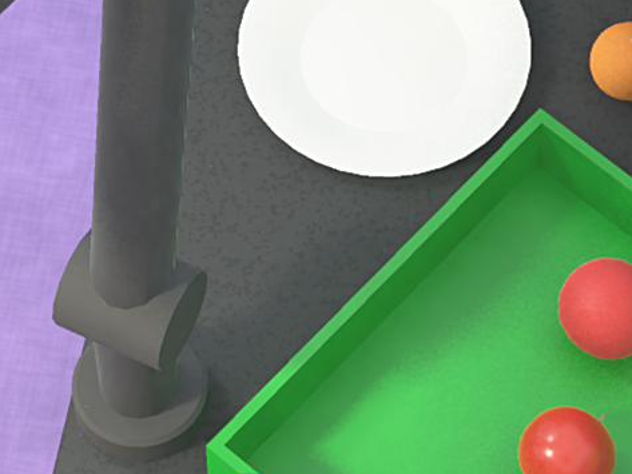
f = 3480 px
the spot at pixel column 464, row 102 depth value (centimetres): 290
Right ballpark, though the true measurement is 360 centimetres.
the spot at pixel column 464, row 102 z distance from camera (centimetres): 360
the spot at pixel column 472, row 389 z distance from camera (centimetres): 346
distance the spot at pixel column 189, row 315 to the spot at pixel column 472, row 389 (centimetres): 35
